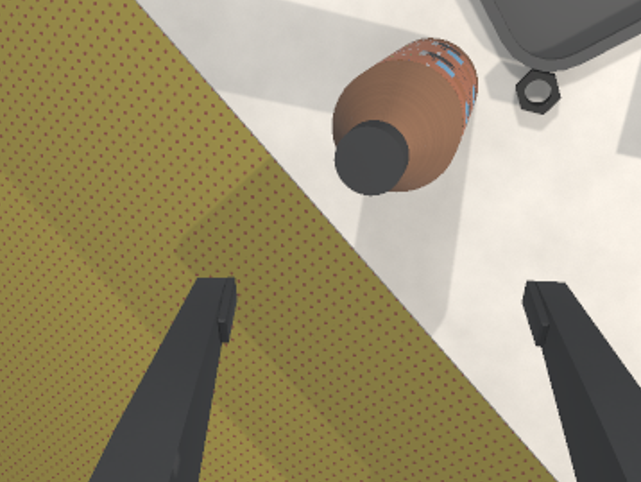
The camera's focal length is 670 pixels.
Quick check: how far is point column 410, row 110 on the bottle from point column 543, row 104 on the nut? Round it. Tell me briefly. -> roughly 16 centimetres
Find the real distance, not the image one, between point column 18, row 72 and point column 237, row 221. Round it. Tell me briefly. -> Looks like 58 centimetres.
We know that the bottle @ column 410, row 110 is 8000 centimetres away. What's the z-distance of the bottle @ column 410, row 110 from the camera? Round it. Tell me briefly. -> I think there's been a mix-up: it looks like 30 centimetres, not 8000 centimetres.
